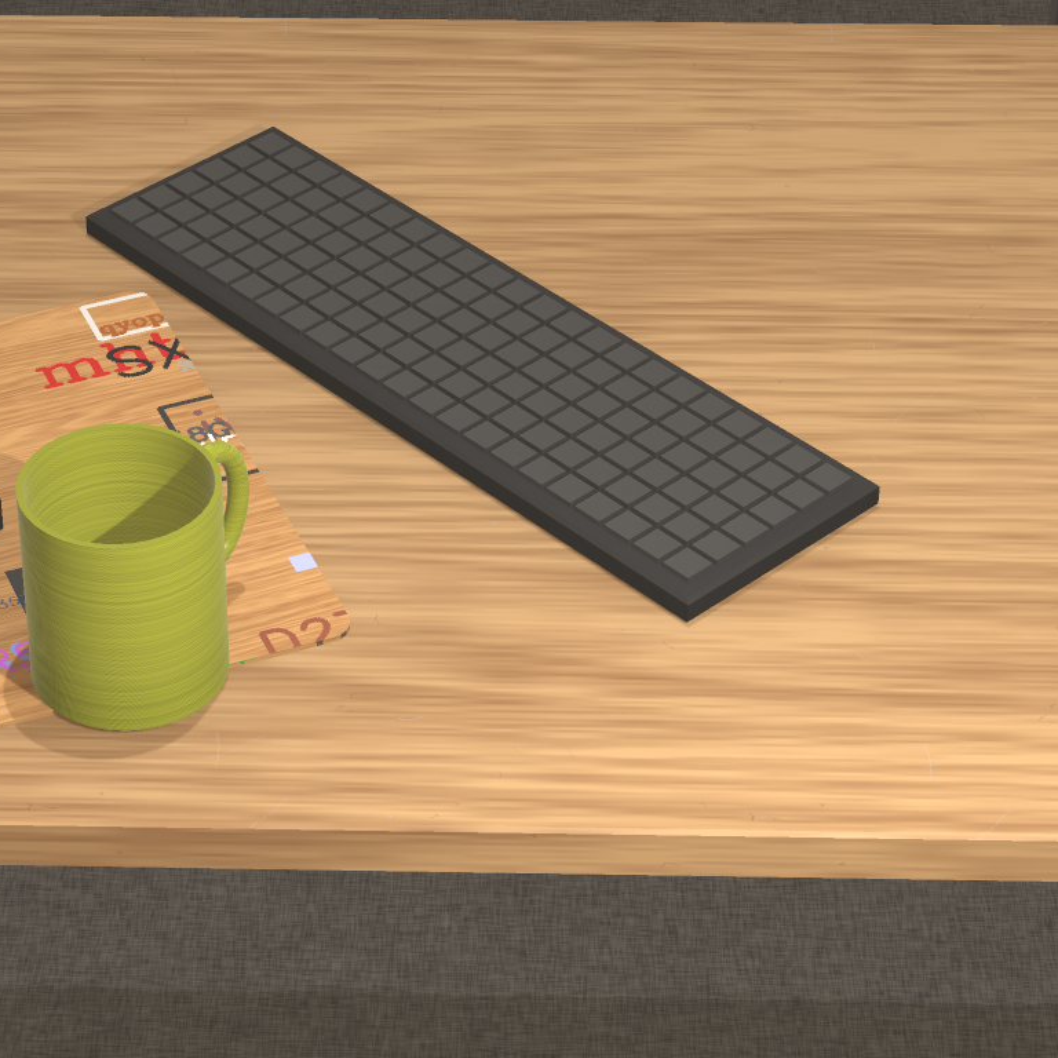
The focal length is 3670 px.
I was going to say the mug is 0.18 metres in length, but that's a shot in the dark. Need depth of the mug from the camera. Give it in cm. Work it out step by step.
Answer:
Real span: about 13.4 cm
Edge pixels: (132, 423), (132, 729)
Apparent span = 729 - 423 = 306 px
Distance = focal length * real span / apparent span = 3670 * 13.4 / 306 = 160.7 cm
